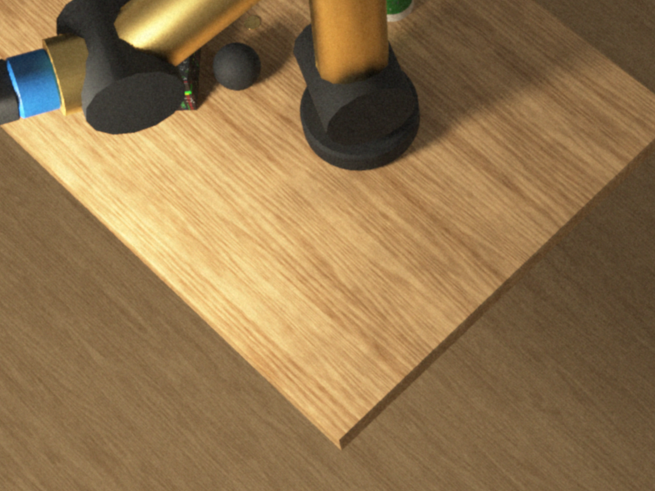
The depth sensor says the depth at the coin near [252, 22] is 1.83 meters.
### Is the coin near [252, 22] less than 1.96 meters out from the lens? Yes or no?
yes

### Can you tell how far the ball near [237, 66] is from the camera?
1.76 meters

